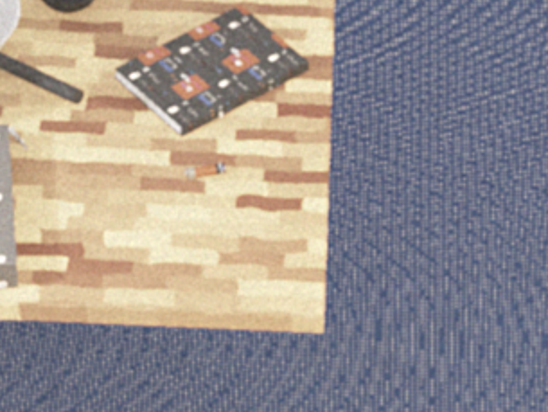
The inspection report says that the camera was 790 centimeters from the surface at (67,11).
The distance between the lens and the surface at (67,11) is 790 centimeters.
